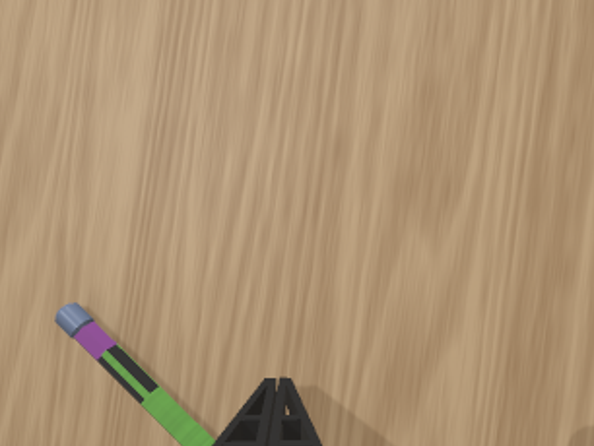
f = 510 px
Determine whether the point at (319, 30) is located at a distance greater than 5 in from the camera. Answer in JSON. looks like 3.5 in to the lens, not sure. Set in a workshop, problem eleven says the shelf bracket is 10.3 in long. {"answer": true}
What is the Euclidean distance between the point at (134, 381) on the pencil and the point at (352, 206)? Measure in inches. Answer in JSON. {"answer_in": 3}
